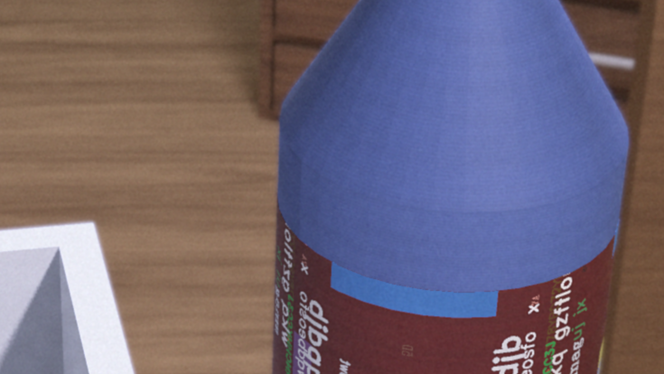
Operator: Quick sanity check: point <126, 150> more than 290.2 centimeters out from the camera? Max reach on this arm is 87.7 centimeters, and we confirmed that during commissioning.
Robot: no
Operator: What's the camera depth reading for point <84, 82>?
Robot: 252.3 centimeters
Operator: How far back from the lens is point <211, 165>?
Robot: 235.9 centimeters
